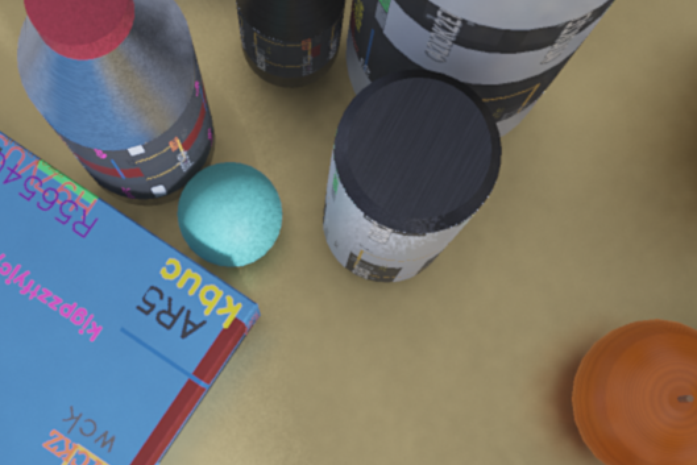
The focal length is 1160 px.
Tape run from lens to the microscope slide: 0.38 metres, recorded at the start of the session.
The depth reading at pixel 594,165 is 0.51 metres.
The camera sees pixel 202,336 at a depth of 0.44 metres.
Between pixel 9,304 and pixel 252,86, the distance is 0.14 metres.
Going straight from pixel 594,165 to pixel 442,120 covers 0.16 metres.
